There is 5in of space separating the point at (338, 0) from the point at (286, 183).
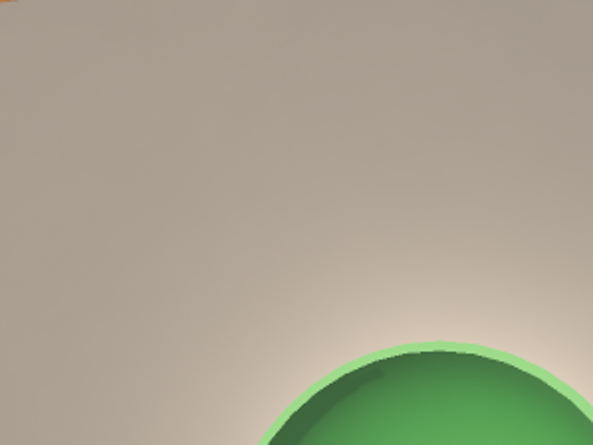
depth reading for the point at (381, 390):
15in
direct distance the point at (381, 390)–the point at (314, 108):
8in
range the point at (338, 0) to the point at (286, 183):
5in
